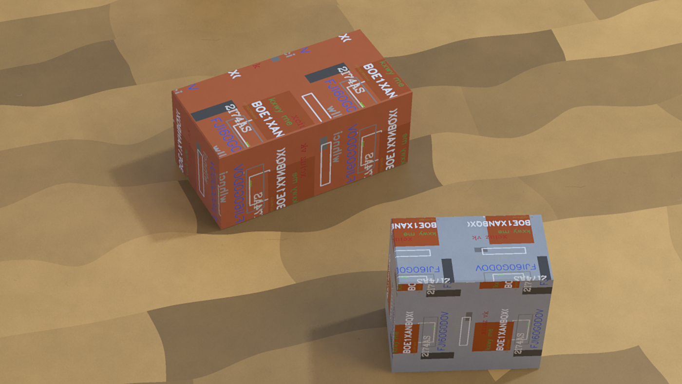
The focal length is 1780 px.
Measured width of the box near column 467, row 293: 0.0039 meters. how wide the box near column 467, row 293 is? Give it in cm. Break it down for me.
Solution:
0.0039 meters can't be right, so I'll go by the picture.
Depth: about 103.6 cm
Endpoints: (386, 295), (551, 291)
Size in the image = sqrt((551 - 386)^2 + (295 - 291)^2) = 165 px
Physical size = depth * size in the image / focal length = 103.6 * 165 / 1780 = 9.6 cm
